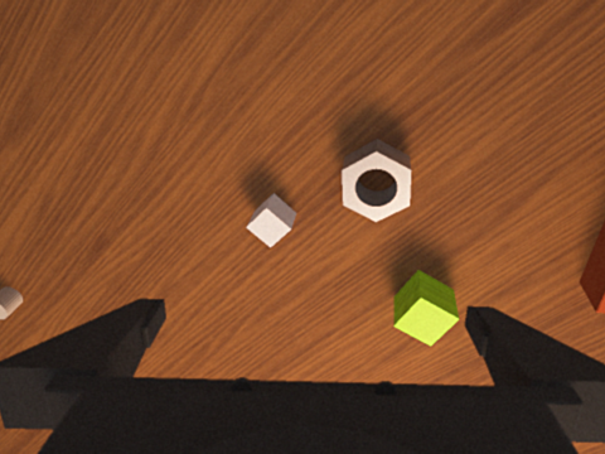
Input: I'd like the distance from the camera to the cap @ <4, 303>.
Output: about 37.3cm
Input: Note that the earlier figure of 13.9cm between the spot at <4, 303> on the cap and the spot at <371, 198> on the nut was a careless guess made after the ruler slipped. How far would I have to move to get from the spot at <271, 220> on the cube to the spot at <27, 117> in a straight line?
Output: about 17cm
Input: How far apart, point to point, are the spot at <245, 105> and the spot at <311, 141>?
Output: about 4.4cm
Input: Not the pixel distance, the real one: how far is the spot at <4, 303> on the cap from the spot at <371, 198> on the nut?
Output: about 30.3cm
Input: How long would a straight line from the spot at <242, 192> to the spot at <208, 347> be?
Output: about 15.3cm
